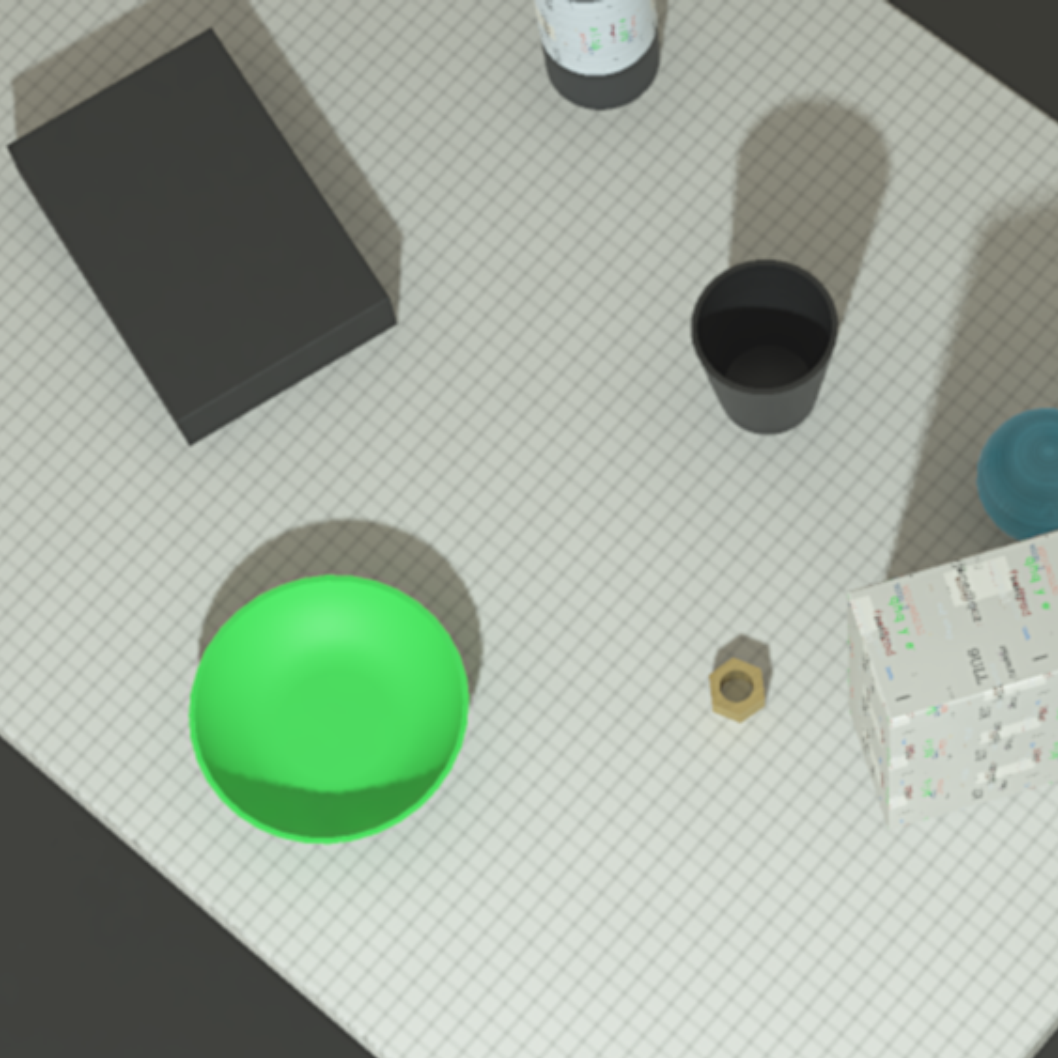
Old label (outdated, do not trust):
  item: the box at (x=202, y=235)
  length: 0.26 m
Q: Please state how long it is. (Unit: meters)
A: 0.19 m.
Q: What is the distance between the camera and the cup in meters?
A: 1.92 m.
